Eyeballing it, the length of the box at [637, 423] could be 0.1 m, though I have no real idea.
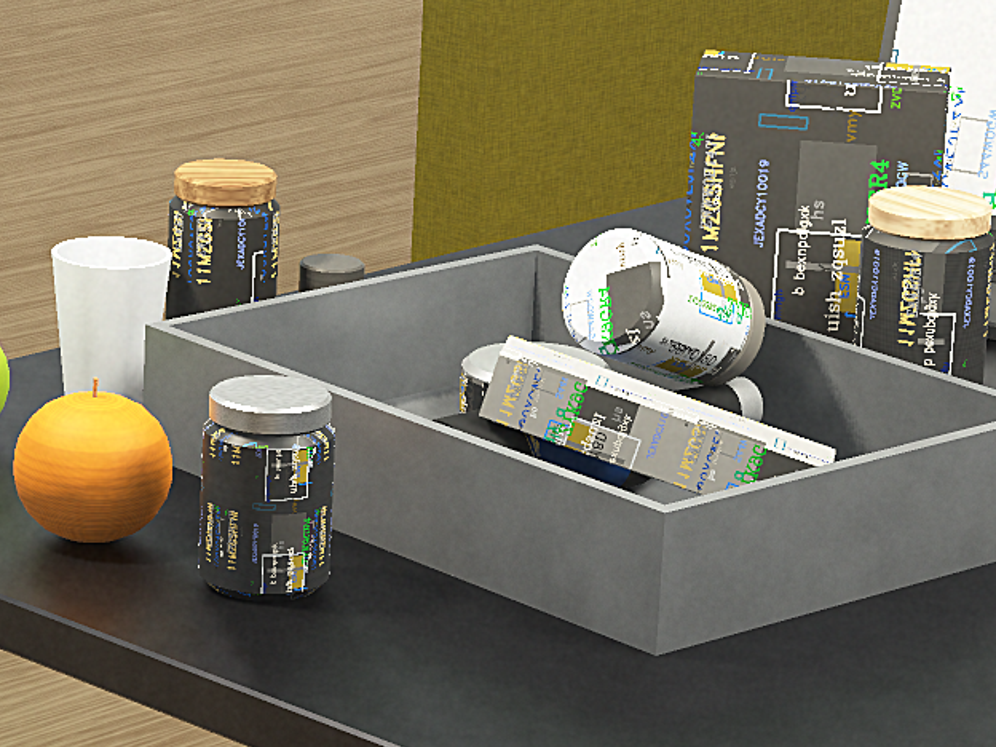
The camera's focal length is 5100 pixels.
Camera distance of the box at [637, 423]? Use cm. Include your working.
Physical size: about 15.8 cm
Edge pixels: (492, 375), (778, 475)
Apparent size = sqrt((778 - 492)^2 + (475 - 375)^2) = 303 px
Distance = focal length * physical size / apparent size = 5100 * 15.8 / 303 = 265.9 cm
